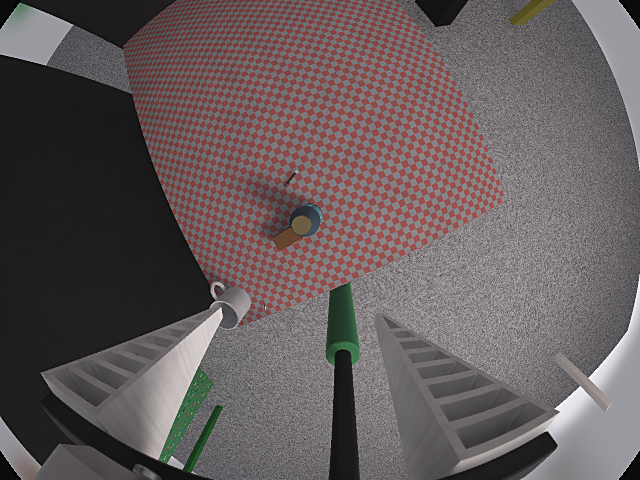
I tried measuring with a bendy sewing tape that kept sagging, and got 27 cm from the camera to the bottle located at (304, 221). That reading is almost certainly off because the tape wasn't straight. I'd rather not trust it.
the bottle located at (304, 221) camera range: 37.1 cm
